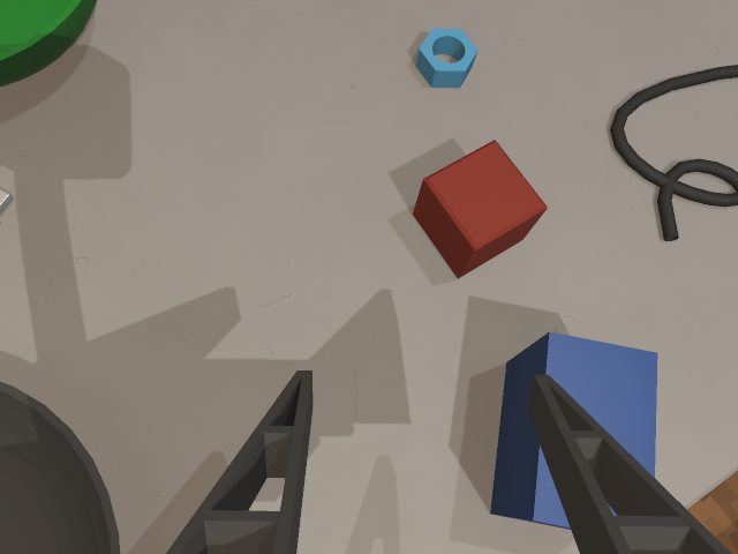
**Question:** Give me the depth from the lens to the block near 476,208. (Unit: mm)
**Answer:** 247mm

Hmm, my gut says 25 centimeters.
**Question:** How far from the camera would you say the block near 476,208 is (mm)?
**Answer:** 247mm

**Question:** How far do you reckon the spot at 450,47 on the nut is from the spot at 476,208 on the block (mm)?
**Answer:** 111mm

